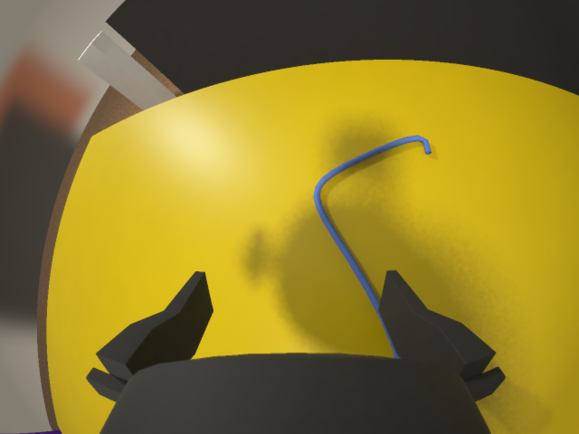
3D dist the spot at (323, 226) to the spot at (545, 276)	0.162 metres
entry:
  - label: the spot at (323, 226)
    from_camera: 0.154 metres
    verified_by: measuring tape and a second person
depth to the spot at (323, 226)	0.154 metres
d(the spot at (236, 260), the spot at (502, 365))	0.2 metres
